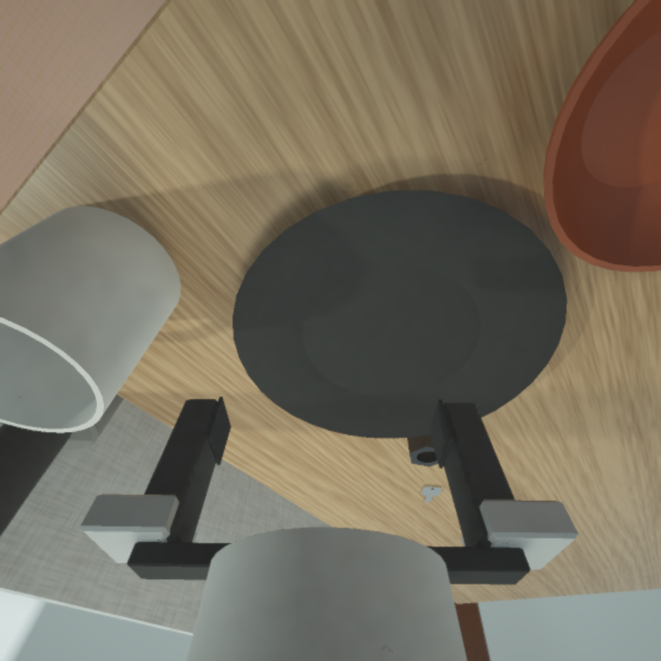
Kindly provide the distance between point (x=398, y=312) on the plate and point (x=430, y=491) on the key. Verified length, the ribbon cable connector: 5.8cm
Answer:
Somewhere around 26.3cm.
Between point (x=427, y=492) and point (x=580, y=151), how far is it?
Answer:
Just about 35.3cm.
